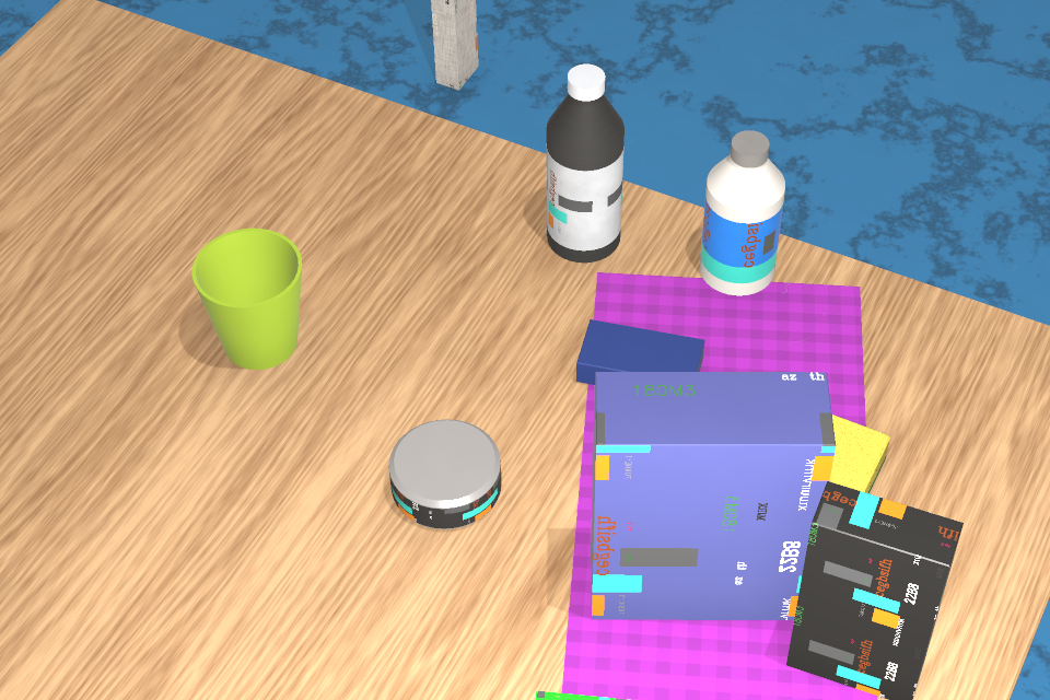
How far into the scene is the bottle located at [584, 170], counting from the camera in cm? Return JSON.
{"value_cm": 150}
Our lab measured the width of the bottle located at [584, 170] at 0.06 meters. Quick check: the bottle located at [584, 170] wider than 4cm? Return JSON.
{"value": true}
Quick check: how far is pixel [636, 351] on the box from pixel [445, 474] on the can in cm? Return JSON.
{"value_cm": 19}
